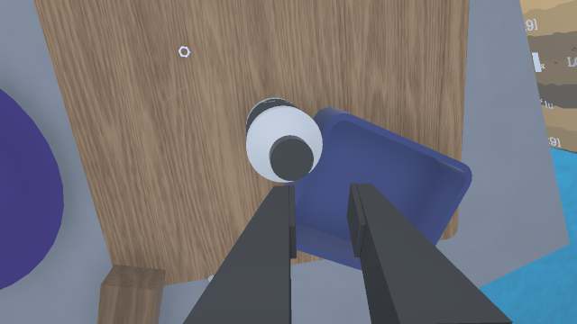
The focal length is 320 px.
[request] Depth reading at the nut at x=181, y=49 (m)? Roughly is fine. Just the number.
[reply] 0.32
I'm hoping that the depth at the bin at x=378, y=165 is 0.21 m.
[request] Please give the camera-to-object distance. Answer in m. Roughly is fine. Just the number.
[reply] 0.38
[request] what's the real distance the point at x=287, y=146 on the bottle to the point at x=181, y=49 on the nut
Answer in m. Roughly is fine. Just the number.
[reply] 0.18
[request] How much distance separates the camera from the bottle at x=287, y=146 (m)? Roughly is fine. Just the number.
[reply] 0.22
